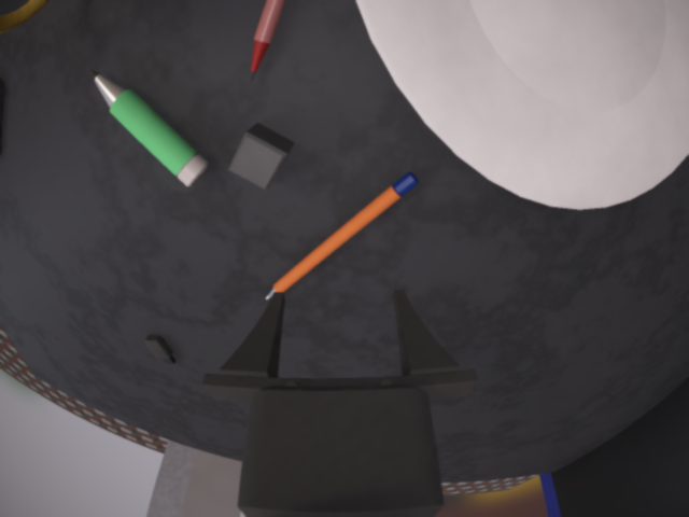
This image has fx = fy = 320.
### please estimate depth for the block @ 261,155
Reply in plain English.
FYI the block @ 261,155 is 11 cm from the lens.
The camera is 11 cm from the block @ 261,155.

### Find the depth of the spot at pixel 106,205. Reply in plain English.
The depth is 14.2 cm.

